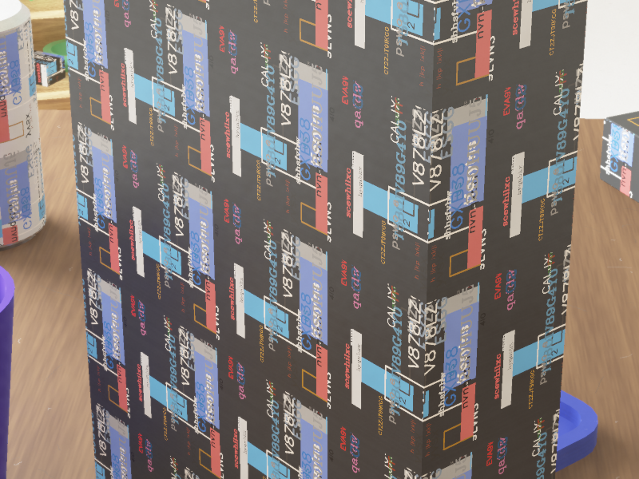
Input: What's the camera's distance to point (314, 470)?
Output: 0.546 metres
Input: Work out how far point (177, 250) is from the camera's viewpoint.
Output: 0.572 metres
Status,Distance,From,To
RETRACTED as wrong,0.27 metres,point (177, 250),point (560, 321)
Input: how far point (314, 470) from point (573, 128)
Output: 0.139 metres
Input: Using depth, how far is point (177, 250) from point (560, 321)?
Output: 0.132 metres
